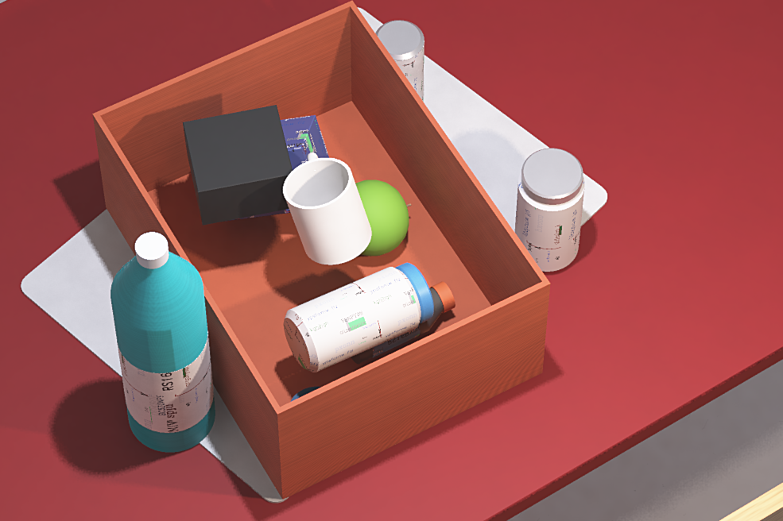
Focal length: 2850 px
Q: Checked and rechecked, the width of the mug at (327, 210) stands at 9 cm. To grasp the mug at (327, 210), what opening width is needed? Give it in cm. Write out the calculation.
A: Real span = 9.0 cm (as stated)
Answer: 9.0 cm
